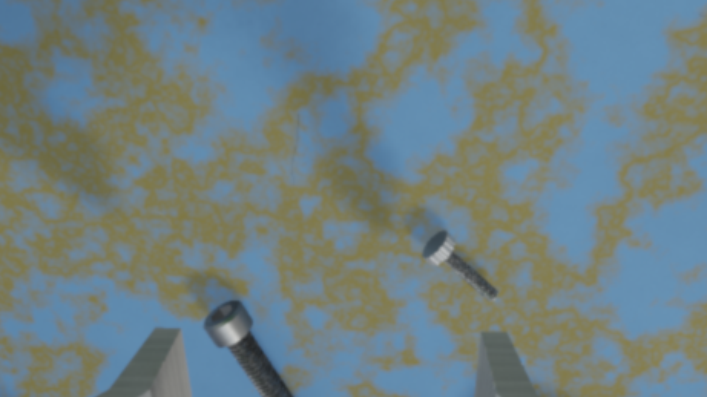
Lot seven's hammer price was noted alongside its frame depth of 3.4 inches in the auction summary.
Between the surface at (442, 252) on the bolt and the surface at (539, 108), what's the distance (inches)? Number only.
1.7

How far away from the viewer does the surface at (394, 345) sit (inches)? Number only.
6.7

